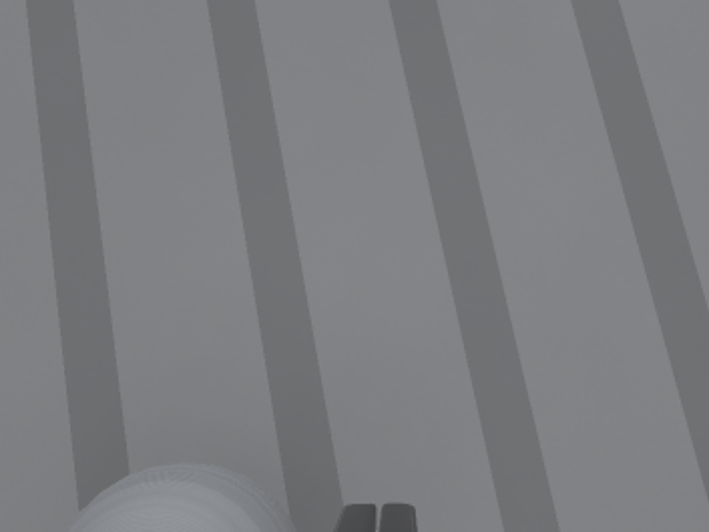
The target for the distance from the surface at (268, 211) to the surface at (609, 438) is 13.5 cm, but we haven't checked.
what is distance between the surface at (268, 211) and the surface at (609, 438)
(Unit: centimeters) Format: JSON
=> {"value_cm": 7.7}
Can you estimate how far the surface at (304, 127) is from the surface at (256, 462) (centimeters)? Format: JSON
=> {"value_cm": 6.4}
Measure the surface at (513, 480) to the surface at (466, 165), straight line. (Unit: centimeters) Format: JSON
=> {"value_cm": 5.9}
